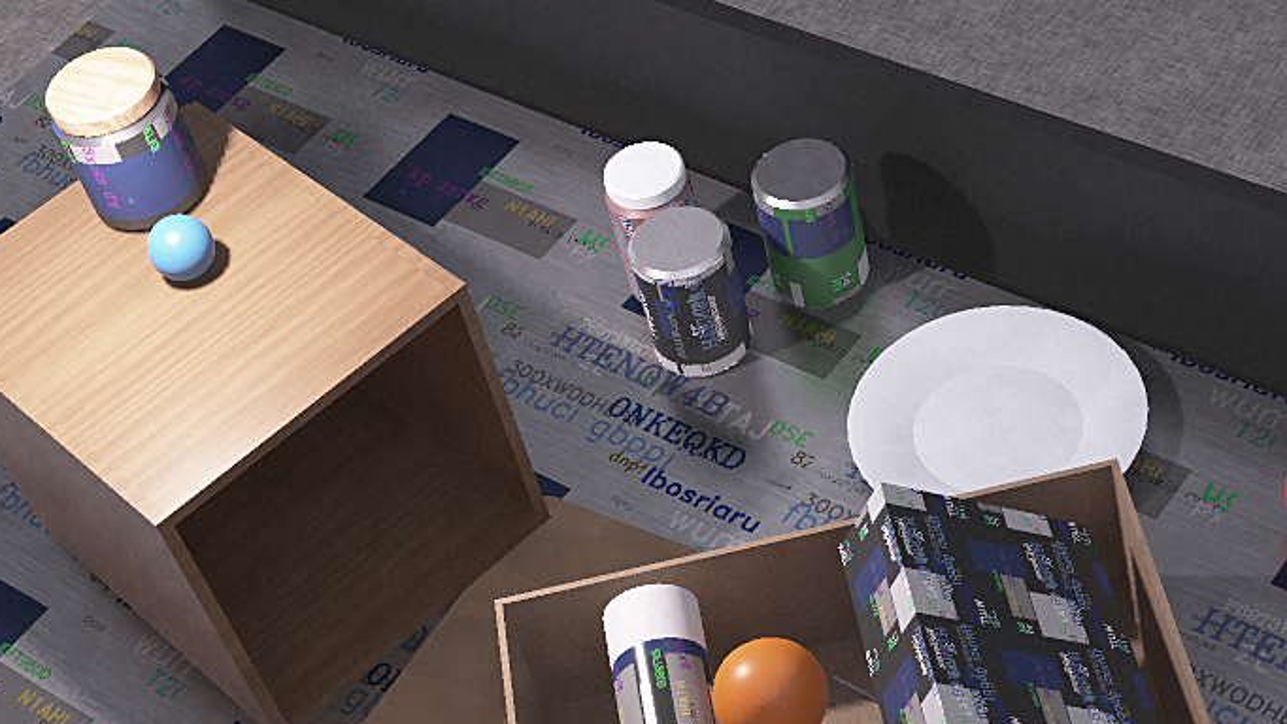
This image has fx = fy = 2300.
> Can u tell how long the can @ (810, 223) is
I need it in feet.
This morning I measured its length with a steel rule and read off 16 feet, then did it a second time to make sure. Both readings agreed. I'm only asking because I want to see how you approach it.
It looks closer to 0.4 feet, so I'd double-check that 16 feet.
